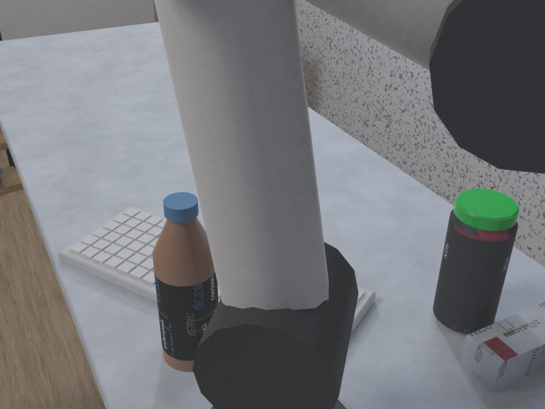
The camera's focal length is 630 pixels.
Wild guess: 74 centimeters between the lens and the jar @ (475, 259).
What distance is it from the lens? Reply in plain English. The camera is 61 centimeters from the jar @ (475, 259).
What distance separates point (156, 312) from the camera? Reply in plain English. 68.8 centimeters, roughly.
